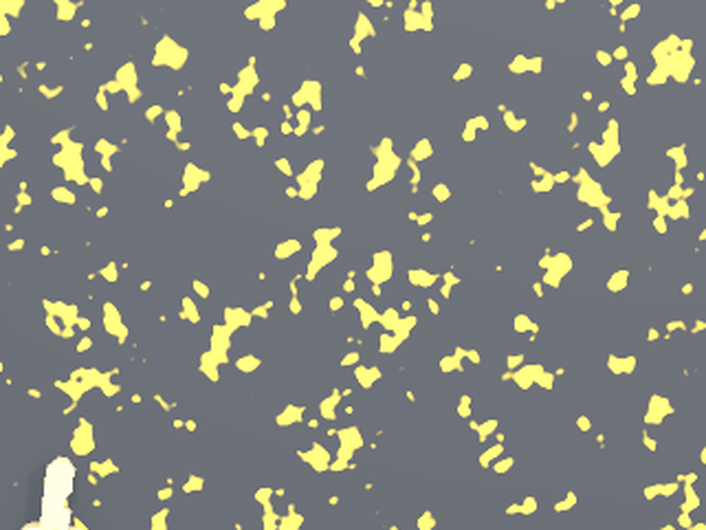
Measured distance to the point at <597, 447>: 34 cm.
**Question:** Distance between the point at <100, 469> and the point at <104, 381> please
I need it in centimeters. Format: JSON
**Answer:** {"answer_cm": 2}

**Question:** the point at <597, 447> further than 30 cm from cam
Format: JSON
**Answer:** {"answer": true}

